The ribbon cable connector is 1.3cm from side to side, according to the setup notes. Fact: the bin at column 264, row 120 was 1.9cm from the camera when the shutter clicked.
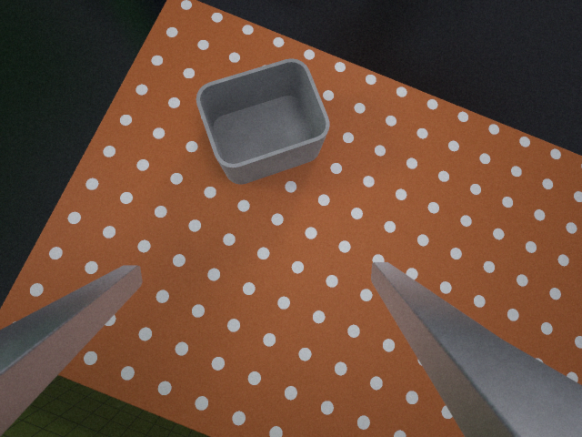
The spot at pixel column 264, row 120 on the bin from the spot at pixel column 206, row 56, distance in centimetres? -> Approximately 15cm
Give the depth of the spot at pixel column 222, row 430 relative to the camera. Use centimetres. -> Approximately 40cm
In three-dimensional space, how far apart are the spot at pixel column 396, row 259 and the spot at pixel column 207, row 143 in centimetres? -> Approximately 35cm
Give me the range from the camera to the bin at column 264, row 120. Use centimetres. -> It looks closer to 46cm, so I'd double-check that 1.9cm.
